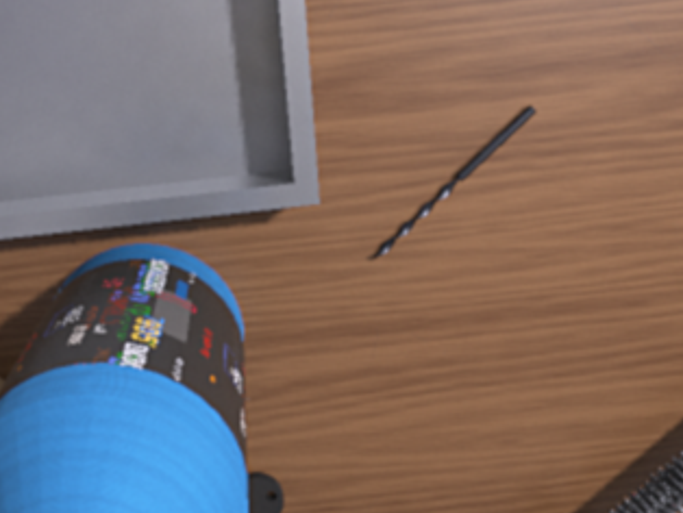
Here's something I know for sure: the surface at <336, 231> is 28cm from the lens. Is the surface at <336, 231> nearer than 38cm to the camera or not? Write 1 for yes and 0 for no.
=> 1
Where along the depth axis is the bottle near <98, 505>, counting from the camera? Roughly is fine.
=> About 15cm.
